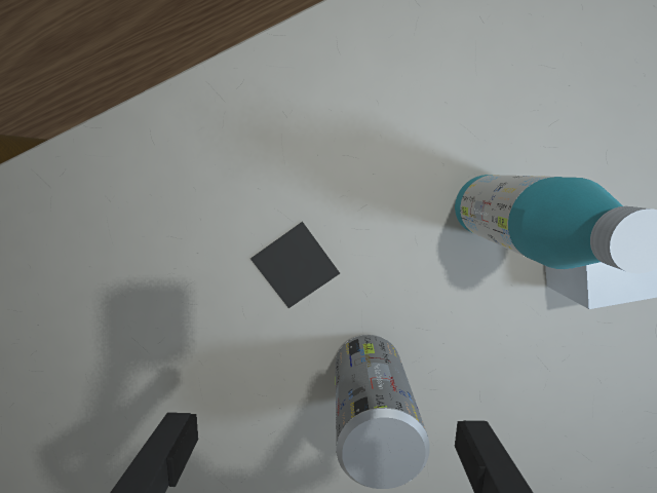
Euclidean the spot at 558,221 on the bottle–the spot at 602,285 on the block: 14 centimeters
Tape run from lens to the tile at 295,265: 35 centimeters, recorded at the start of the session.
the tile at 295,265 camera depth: 35 centimeters
